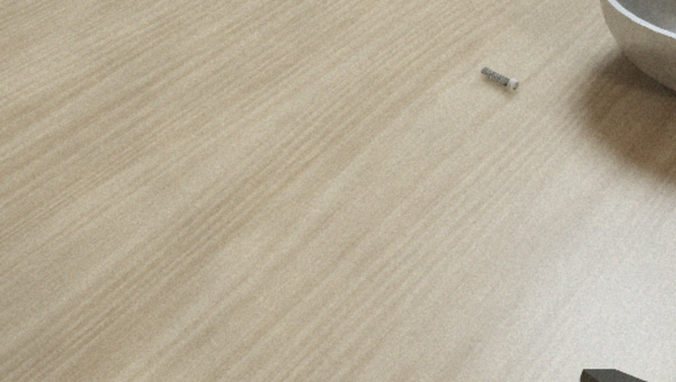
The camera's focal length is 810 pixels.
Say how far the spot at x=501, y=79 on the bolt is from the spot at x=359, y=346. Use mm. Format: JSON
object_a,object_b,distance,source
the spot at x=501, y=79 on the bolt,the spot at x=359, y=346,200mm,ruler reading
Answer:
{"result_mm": 200}
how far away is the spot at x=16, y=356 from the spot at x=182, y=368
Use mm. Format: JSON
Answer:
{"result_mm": 76}
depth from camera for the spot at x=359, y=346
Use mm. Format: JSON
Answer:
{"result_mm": 333}
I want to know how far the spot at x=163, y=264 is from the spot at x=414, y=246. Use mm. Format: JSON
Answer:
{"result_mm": 118}
